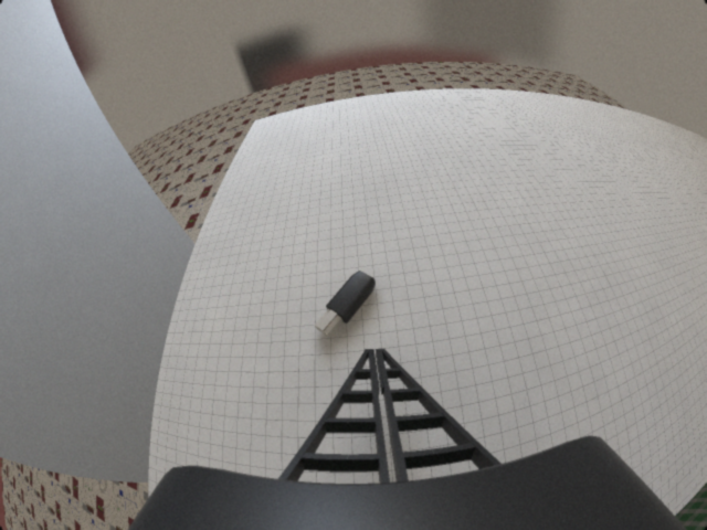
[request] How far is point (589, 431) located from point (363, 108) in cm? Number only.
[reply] 47.4
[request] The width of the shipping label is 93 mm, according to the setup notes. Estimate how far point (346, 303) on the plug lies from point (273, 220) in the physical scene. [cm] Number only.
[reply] 12.9
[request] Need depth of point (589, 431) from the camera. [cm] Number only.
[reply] 10.4
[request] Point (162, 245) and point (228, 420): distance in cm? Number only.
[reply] 61.5
